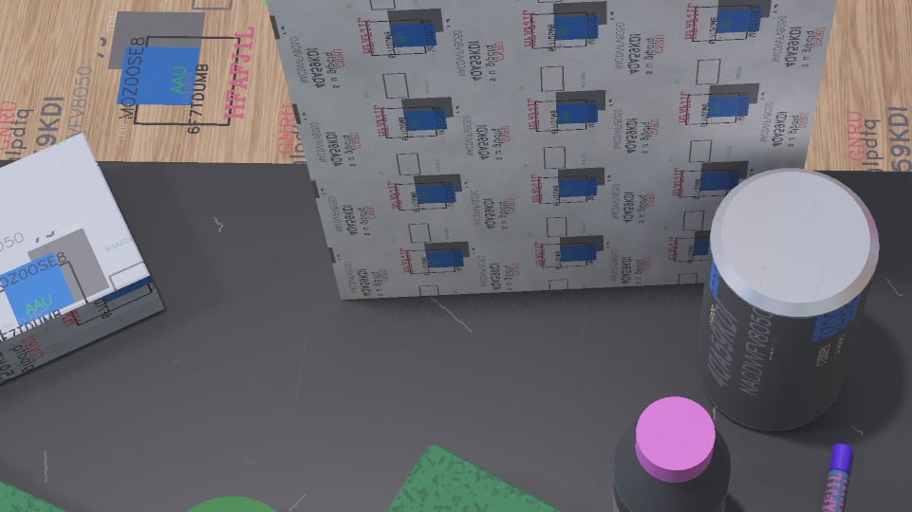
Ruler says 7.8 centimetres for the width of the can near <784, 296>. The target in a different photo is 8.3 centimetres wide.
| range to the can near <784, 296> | 90.2 centimetres |
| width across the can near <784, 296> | 7.8 centimetres |
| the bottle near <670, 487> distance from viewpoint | 90.3 centimetres |
